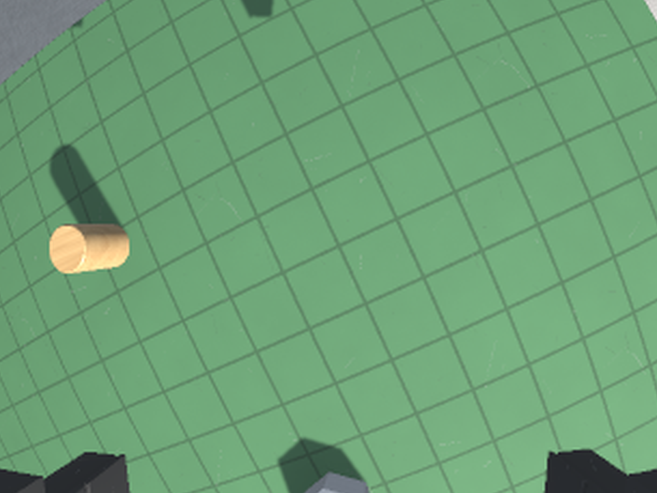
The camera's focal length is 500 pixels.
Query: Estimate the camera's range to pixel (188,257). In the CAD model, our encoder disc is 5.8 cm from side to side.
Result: About 27.5 cm.
